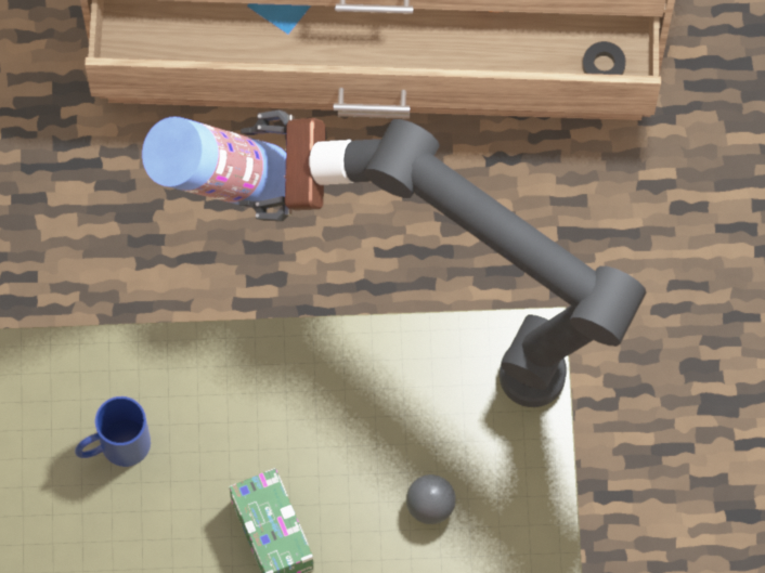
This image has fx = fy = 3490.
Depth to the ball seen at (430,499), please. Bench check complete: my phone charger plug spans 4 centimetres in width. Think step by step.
Real size: about 6.5 cm
Opposite edges: (406, 499), (455, 499)
Size in pixels = 455 - 406 = 49 px
Depth = focal length * real size / size in pixels = 3490 * 6.5 / 49 = 463.0 cm
